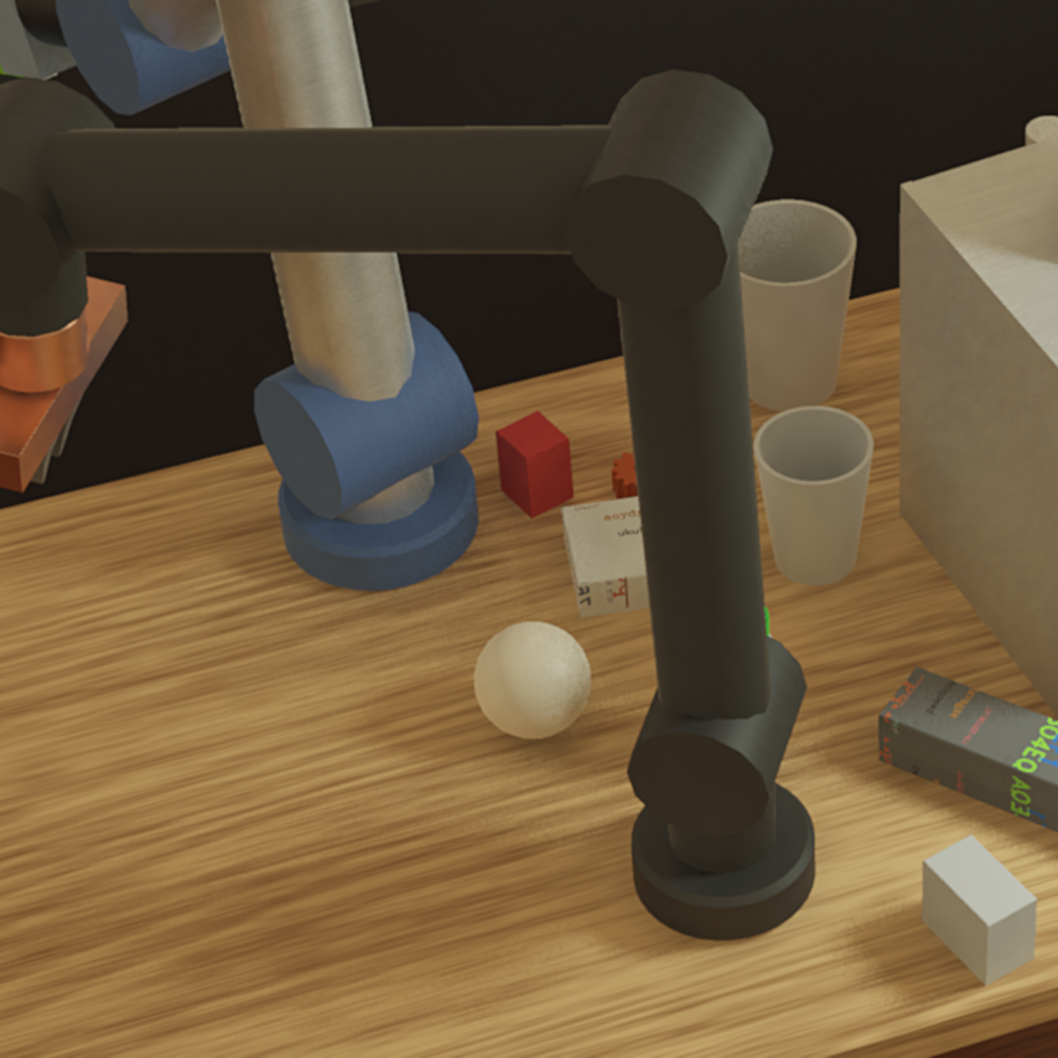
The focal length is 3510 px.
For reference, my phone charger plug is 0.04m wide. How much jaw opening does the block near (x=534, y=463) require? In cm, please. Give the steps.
Depth ≈ 214.6 cm
Edge pixels: (500, 468), (570, 461)
Size in the image = √((570 - 500)² + (468 - 461)²) = 70 px
True size = depth · size in the image / focal length = 214.6 · 70 / 3510 = 4.3 cm
